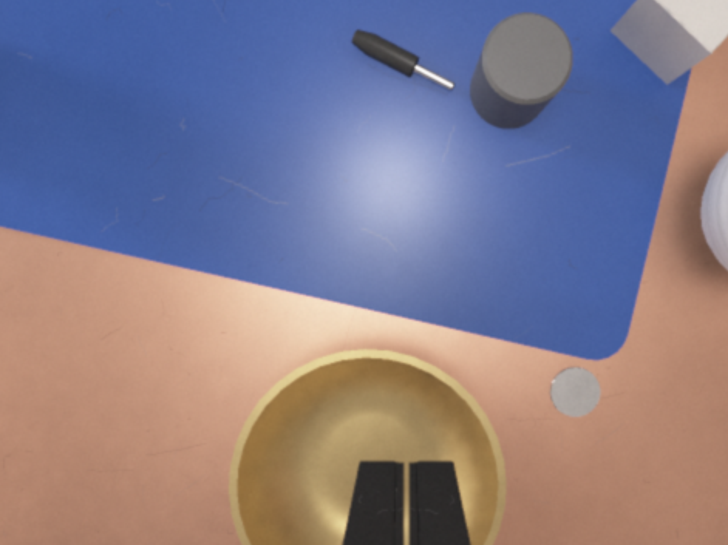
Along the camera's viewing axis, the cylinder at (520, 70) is 18.7 cm out.
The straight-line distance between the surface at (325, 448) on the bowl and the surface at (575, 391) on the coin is 10.9 cm.
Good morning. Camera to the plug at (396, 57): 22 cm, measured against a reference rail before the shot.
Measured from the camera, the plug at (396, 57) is 22 cm away.
